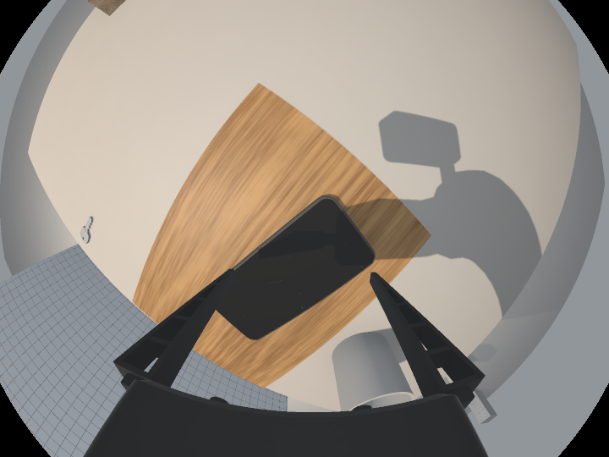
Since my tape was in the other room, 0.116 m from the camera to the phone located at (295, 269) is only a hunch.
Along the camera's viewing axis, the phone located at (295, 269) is 0.175 m out.
